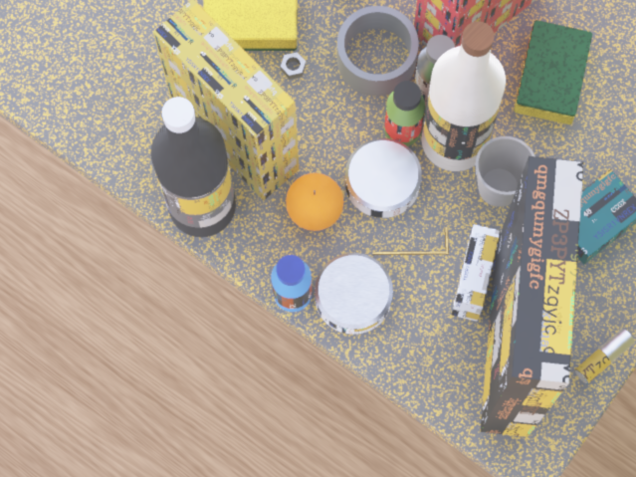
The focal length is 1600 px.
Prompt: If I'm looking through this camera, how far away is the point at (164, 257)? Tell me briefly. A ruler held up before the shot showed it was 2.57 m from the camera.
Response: I'll go with the given 2.57 m.

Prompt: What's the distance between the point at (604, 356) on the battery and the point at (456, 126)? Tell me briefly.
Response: It comes to 0.3 m.

